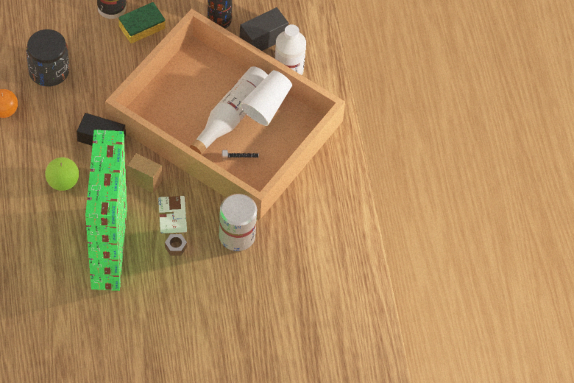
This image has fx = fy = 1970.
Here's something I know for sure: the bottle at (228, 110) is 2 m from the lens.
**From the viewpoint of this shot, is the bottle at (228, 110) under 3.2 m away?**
Yes

